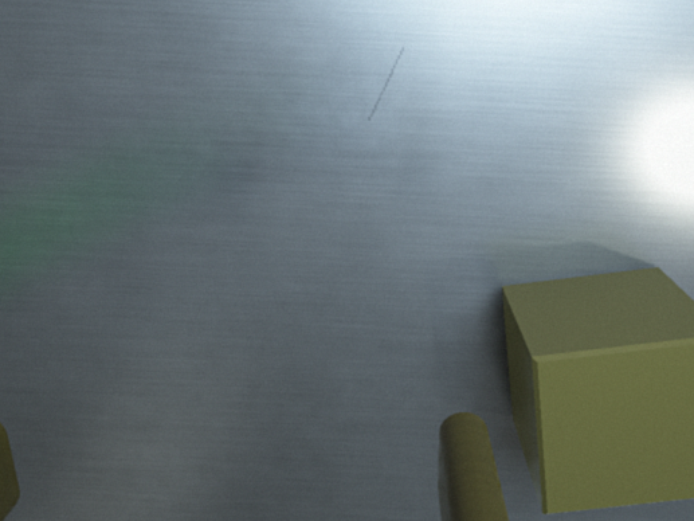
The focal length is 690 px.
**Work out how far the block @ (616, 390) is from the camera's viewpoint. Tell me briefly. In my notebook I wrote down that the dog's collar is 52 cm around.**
About 20.7 cm from the camera.

